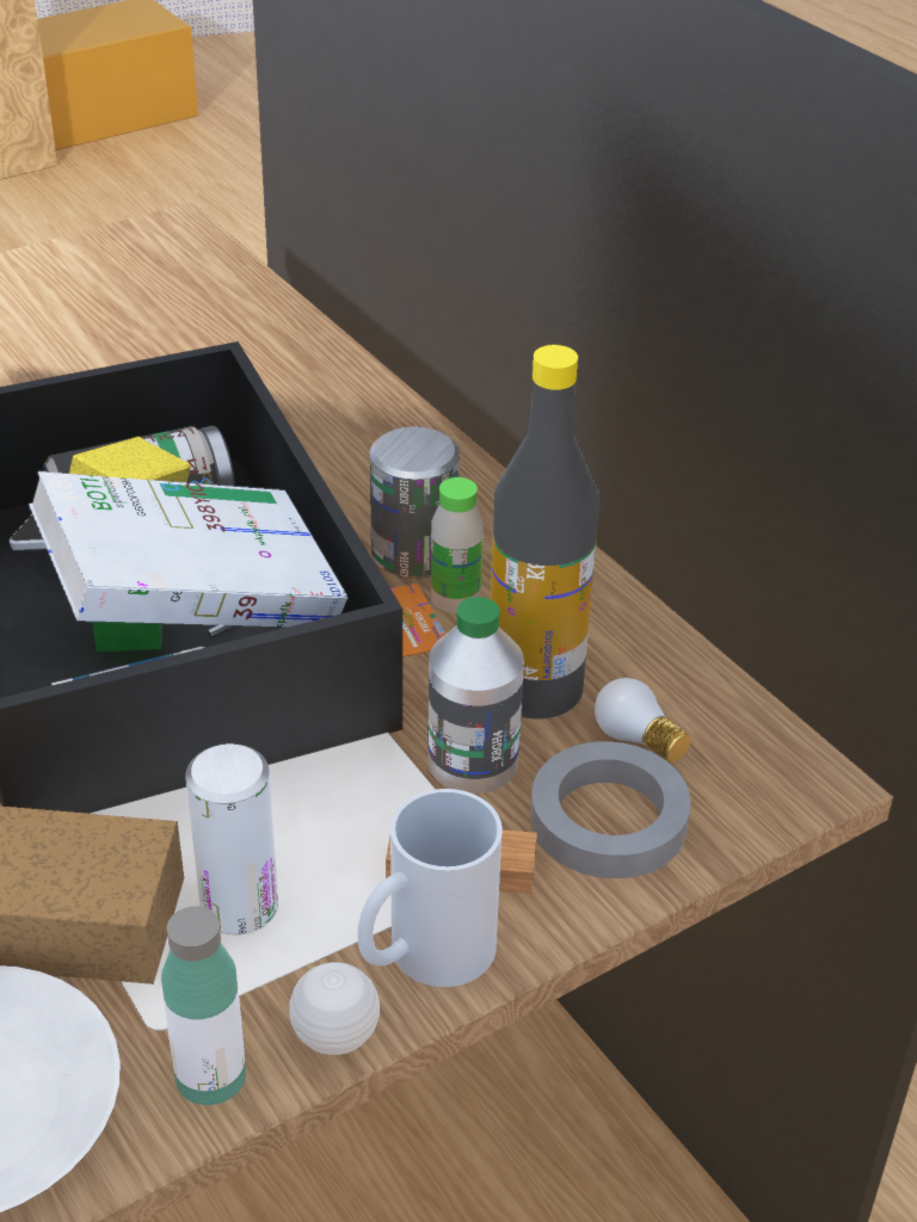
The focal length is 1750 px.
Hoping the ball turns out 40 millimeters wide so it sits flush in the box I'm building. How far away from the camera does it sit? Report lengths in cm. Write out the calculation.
Physical size ≈ 5.5 cm
Edges: (289, 1008), (379, 1008)
Size in pixels = 379 - 289 = 90 px
Distance = focal length · physical size / size in pixels = 1750 · 5.5 / 90 = 106.9 cm
